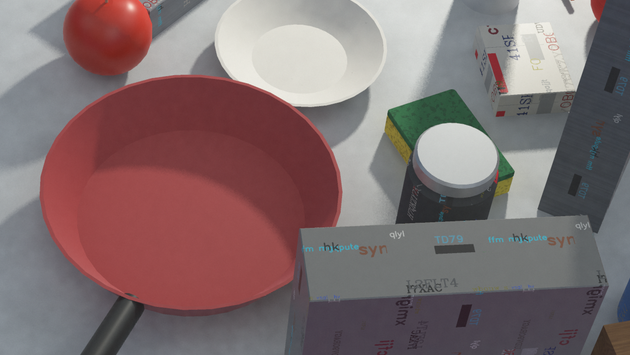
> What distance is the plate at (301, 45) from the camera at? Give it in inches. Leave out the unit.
50.4
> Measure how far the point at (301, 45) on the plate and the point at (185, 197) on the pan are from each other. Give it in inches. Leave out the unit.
8.1
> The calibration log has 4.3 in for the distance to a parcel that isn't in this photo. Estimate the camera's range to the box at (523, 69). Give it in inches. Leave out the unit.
49.2
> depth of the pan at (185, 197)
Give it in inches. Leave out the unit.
45.5
